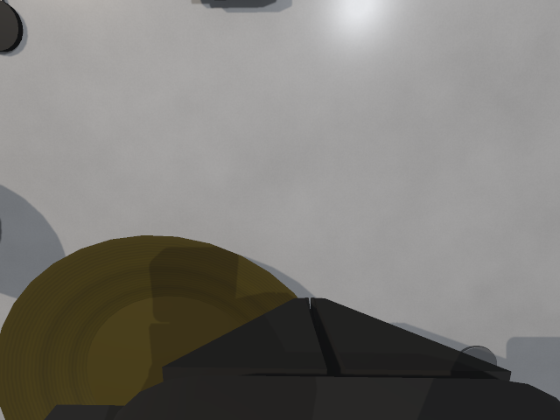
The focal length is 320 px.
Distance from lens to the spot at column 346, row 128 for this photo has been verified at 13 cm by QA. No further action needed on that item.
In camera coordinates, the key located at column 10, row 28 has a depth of 12.1 cm.
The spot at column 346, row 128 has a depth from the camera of 13 cm.
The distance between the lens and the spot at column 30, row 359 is 14.1 cm.
